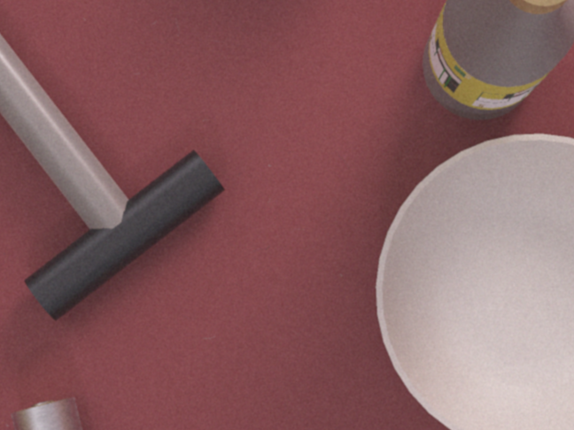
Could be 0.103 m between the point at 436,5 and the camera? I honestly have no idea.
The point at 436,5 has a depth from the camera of 0.941 m.
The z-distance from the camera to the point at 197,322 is 0.927 m.
